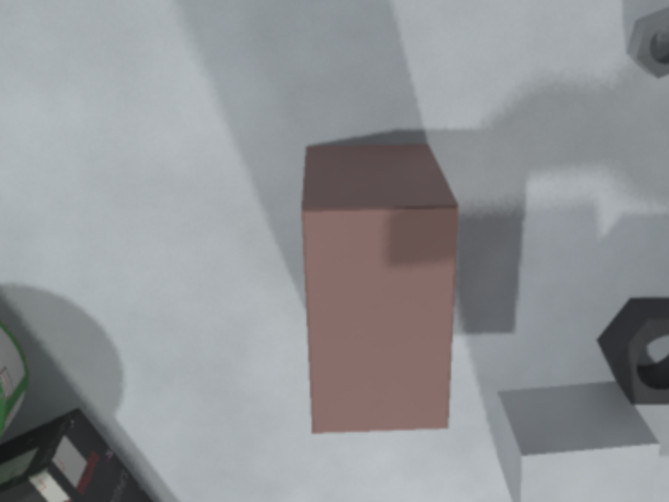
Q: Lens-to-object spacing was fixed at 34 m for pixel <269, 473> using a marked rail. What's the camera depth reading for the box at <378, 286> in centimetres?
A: Approx. 23.2 cm
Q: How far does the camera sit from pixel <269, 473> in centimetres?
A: About 34.3 cm, going by the photo. Is 34 m a typo?
